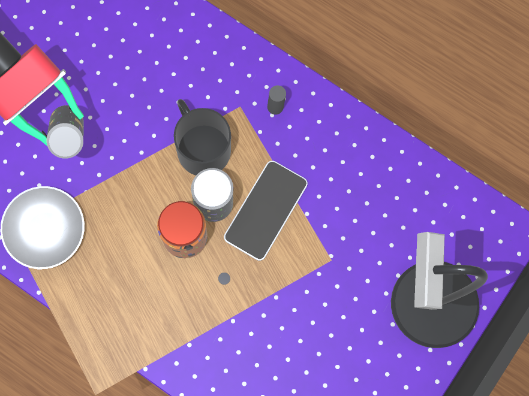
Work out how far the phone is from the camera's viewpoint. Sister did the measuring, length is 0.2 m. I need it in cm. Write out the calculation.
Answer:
Physical size ≈ 20.0 cm (your figure)
Endpoints: (241, 250), (289, 169)
Size in the image = √((289 − 241)² + (250 − 169)²) = 94 px
Focal length ≈ 920 px
Depth = focal length × physical size / size in the image = 920 × 20.0 / 94 = 195.7 cm
